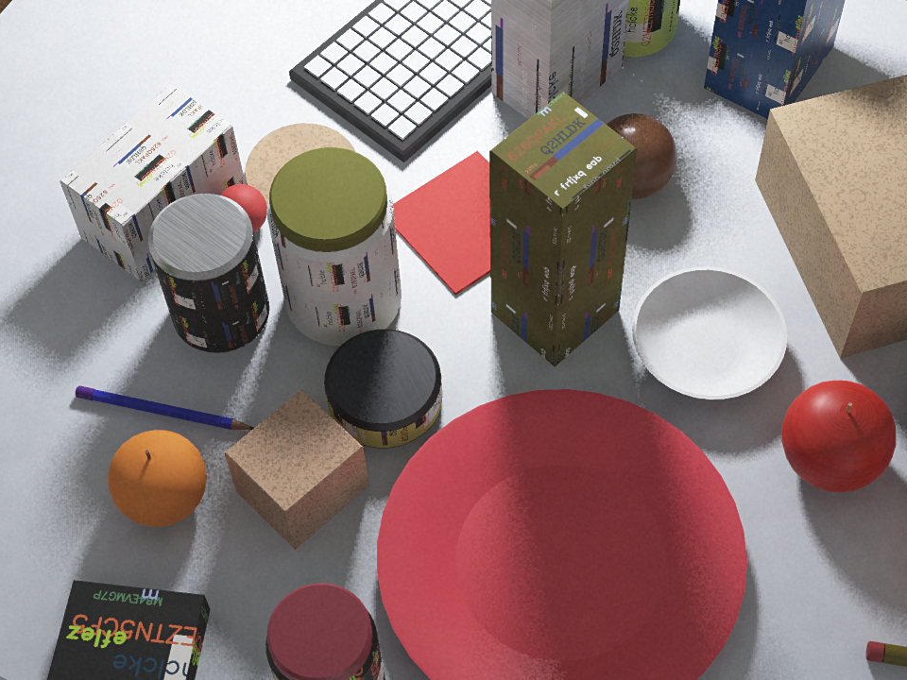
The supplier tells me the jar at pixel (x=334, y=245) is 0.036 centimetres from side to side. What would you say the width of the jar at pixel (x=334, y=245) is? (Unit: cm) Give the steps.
0.036 centimetres can't be right, so I'll go by the picture.
Distance from the camera: about 120.0 cm
Opposite edges: (276, 257), (395, 232)
Span in the image = sqrt((395 - 276)^2 + (257 - 232)^2) = 122 px
Focal length: about 1700 px
Actual span = distance from the camera * span in the image / focal length = 120.0 * 122 / 1700 = 8.6 cm
